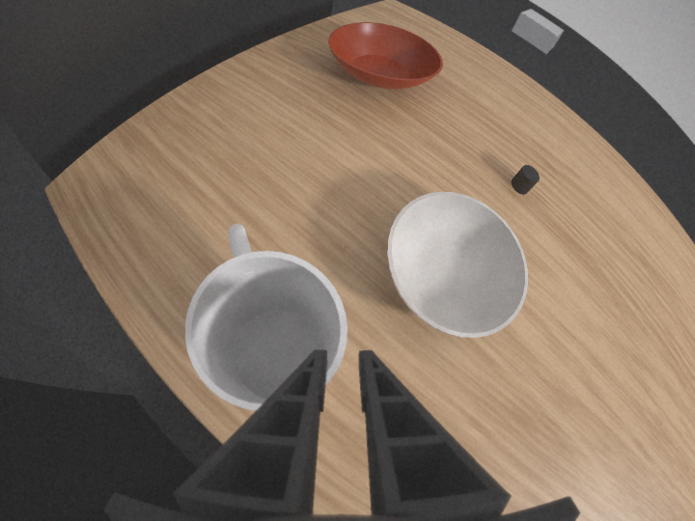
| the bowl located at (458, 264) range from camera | 0.27 m |
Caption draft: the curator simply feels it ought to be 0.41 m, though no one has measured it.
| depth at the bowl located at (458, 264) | 0.27 m |
